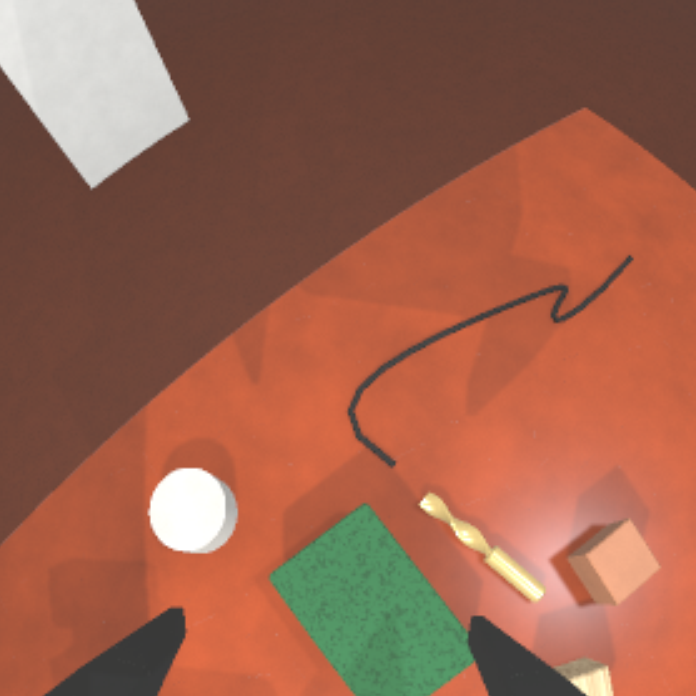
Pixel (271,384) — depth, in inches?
12.9 inches
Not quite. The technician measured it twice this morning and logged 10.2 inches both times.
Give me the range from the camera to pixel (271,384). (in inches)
10.2 inches
